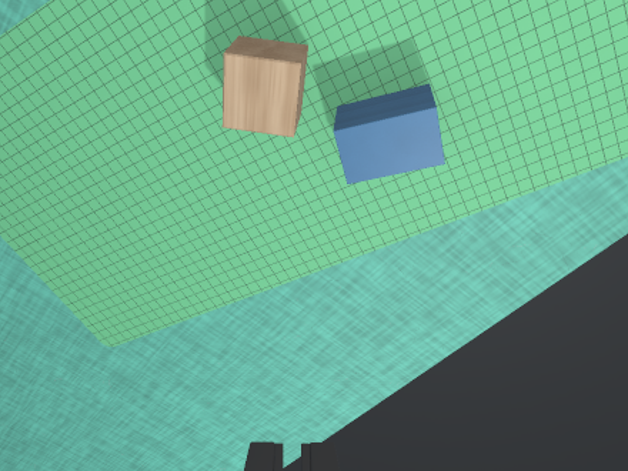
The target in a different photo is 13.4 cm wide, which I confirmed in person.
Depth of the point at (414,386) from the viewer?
The depth of the point at (414,386) is 142.3 cm.

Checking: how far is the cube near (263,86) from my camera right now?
The cube near (263,86) sits 33.9 cm from the camera.

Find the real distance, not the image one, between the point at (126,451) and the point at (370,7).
The vector from the point at (126,451) to the point at (370,7) has a length of 56.8 cm.

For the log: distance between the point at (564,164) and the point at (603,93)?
From the point at (564,164) to the point at (603,93) it is 5.4 cm.

